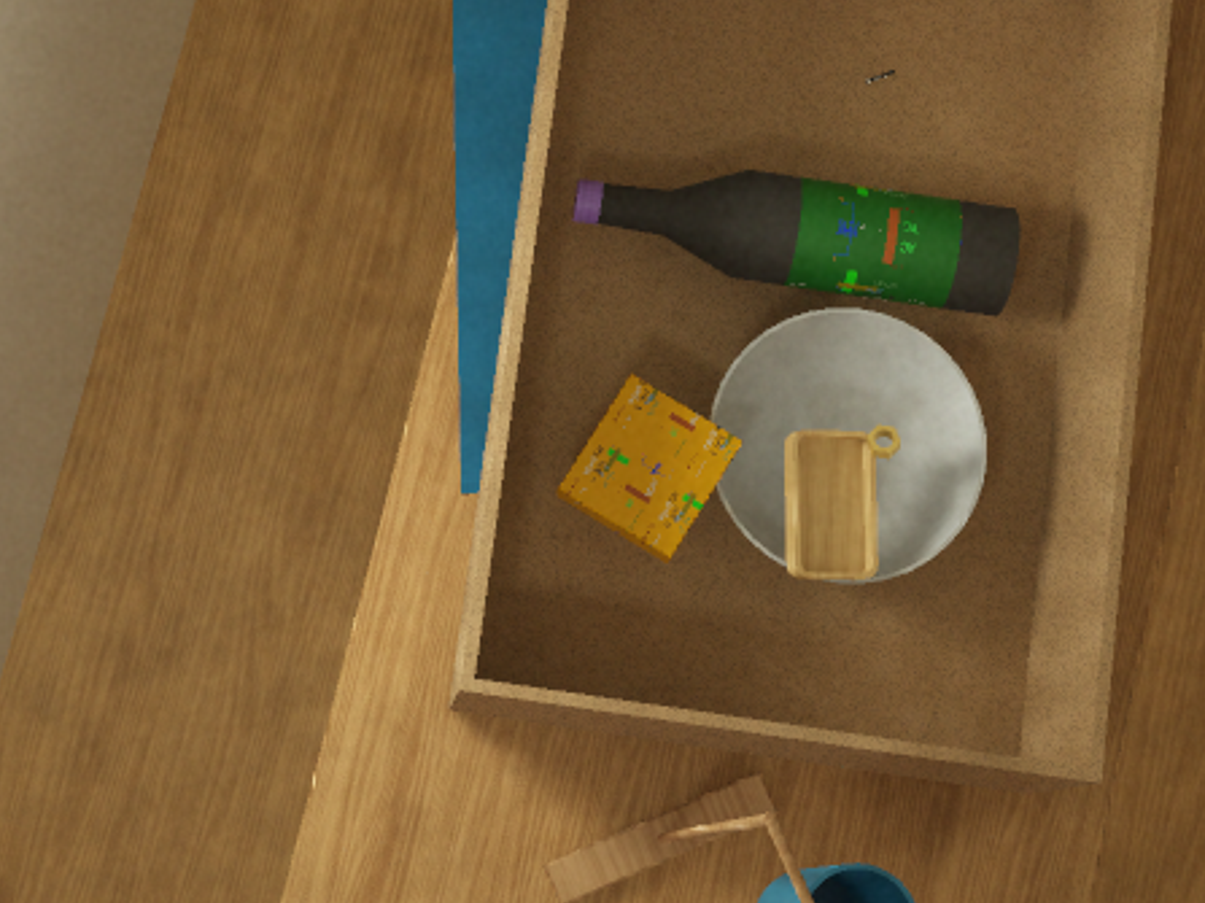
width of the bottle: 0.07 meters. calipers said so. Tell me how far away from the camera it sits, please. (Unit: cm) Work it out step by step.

Actual span ≈ 7.0 cm (as stated)
Edge pixels: (788, 283), (803, 179)
Span in pixels = √((803 - 788)² + (283 - 179)²) = 105 px
Focal length ≈ 2470 px
Depth = focal length × actual span / span in pixels = 2470 × 7.0 / 105 = 164.7 cm
